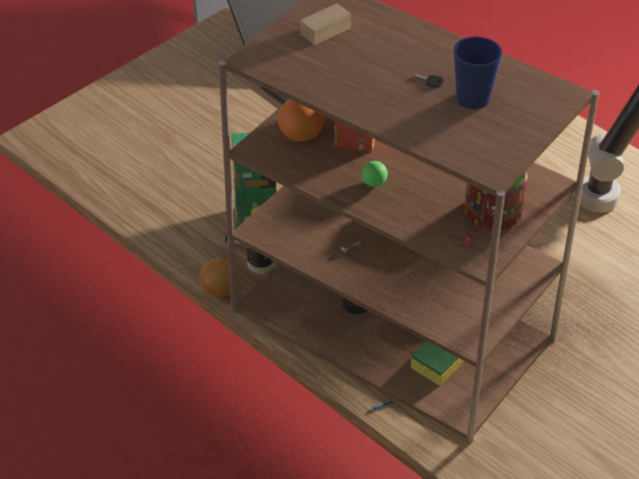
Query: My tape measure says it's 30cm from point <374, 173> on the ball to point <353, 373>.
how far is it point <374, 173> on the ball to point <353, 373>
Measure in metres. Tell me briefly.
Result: Straight line: 0.3 m.
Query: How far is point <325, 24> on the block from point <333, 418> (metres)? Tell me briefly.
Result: 0.96 m
